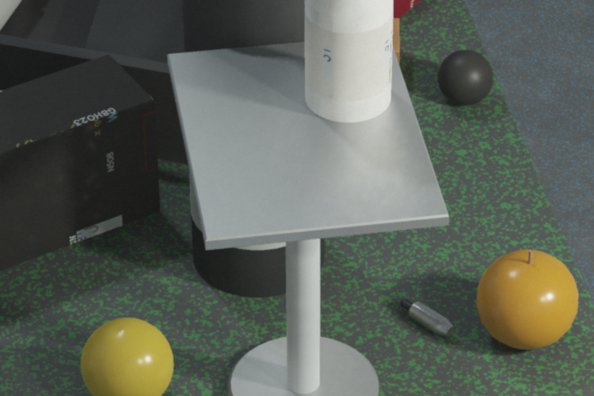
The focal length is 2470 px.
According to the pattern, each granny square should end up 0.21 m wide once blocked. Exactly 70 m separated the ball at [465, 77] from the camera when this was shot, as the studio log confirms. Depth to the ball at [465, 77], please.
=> It looks closer to 1.8 m, so I'd double-check that 70 m.
